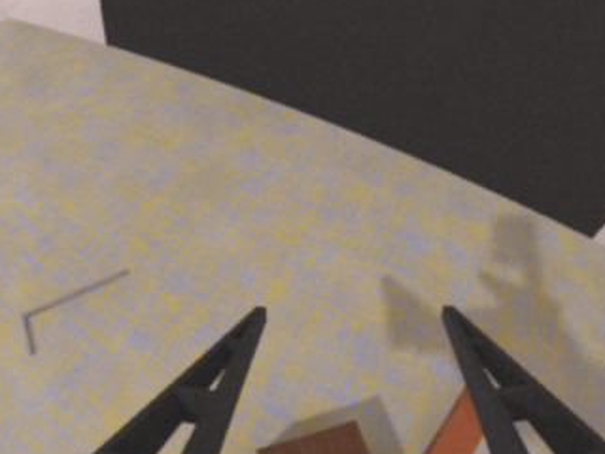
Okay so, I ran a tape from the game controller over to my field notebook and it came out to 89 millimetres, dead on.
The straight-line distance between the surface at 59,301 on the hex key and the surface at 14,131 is 223 millimetres.
